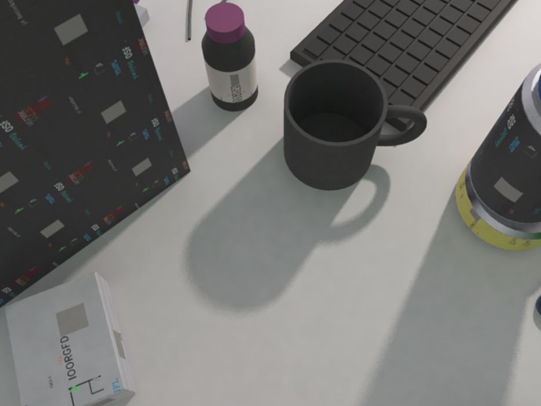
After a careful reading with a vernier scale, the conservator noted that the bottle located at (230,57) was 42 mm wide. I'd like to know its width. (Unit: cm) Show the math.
True span = 4.2 cm, as given
There's nothing to calculate: the width is 4.2 cm.
